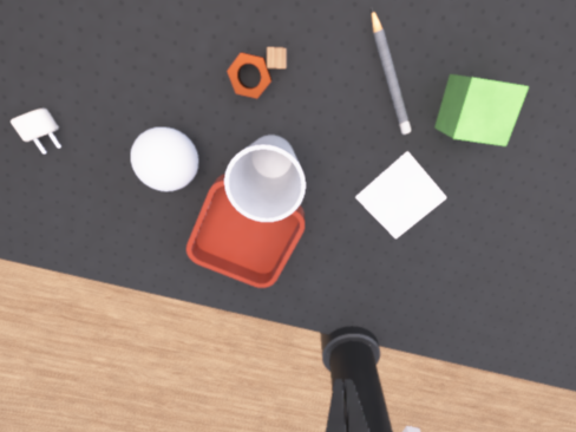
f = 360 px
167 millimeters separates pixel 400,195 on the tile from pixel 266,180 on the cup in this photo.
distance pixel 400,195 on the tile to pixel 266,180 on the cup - 167 millimeters
